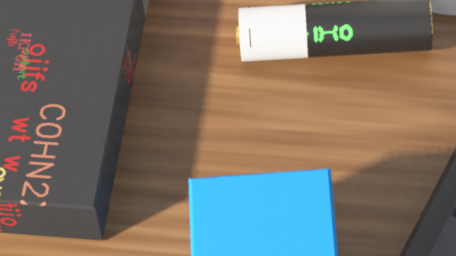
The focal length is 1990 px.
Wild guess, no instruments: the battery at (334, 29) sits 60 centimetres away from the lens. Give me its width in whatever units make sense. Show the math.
Depth ≈ 67.2 cm
Edges: (332, 3), (335, 55)
Size in pixels = sqrt((335 - 332)^2 + (55 - 3)^2) = 52 px
Physical size = depth * size in pixels / focal length = 67.2 * 52 / 1990 = 1.8 cm
